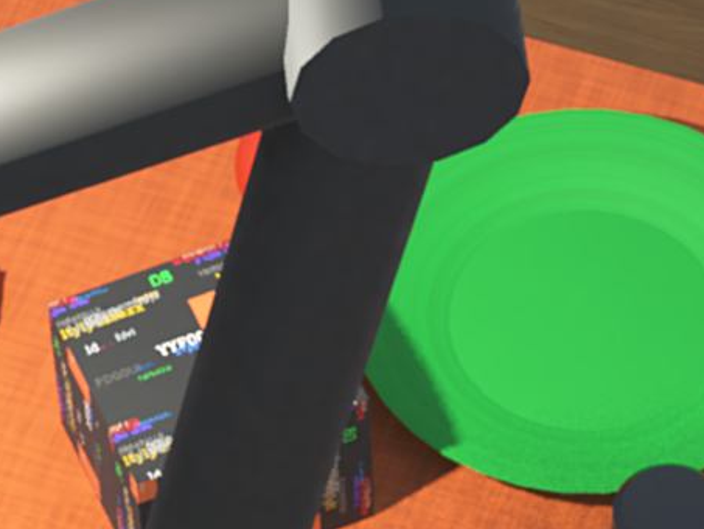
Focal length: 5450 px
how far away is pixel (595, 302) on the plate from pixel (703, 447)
0.4 feet
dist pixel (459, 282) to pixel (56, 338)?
0.7 feet
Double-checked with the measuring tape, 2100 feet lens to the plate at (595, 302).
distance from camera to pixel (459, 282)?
9 feet
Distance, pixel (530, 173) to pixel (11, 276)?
0.9 feet
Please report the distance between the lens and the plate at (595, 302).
It looks closer to 9 feet, so I'd double-check that 2100 feet.
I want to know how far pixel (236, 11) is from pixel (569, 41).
6.3 feet
